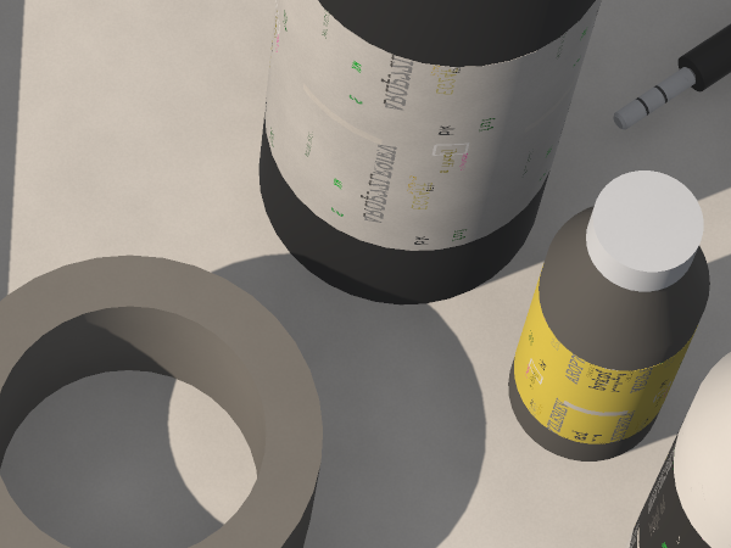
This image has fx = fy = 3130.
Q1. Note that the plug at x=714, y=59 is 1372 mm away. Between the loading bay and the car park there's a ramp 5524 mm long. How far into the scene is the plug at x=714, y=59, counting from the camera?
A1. 1372 mm

